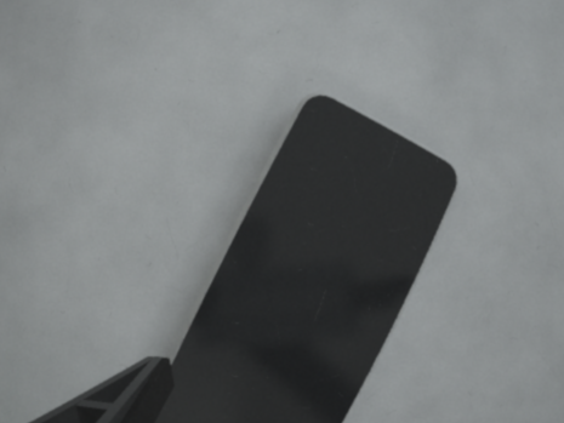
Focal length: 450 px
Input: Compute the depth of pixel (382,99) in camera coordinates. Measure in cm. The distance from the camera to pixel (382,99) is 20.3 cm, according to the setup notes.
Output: 20.3 cm.
